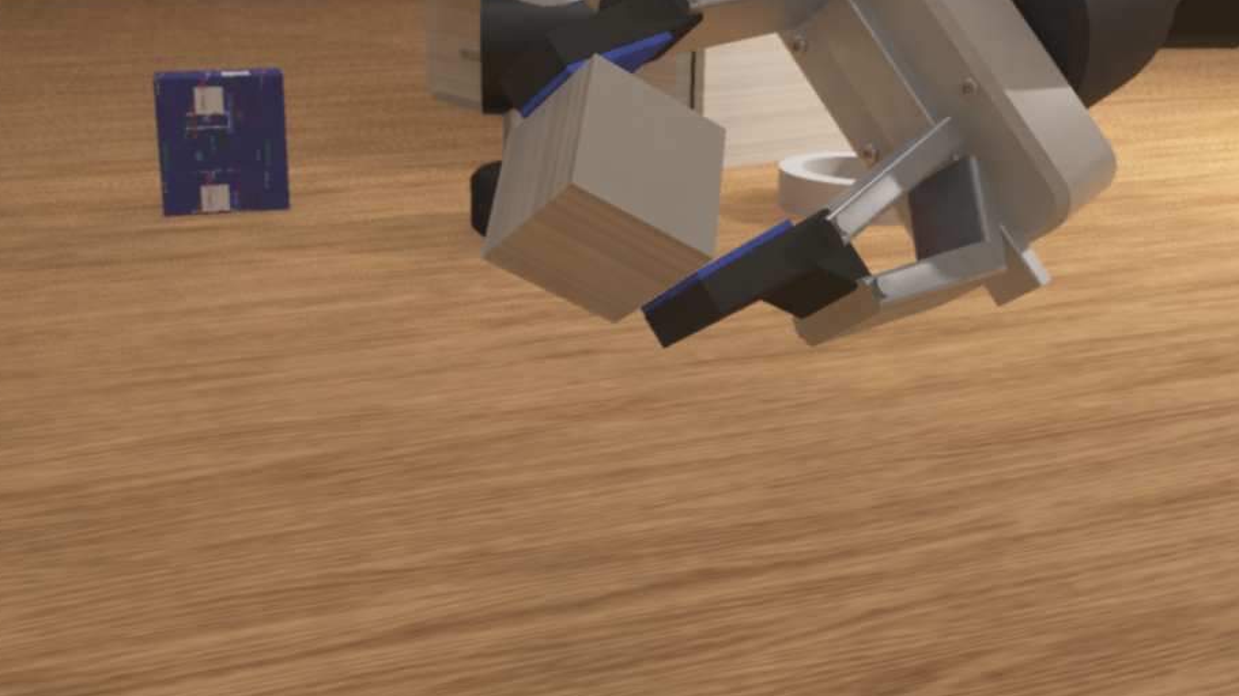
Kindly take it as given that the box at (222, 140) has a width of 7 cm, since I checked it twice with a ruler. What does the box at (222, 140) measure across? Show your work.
True size ≈ 7.0 cm (your figure)
No estimate is needed, so the answer is 7.0 cm.
